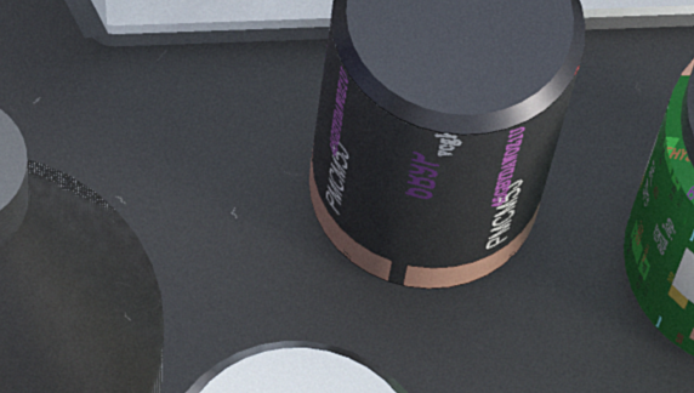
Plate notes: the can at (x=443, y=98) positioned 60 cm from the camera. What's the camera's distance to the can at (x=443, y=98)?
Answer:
60 cm
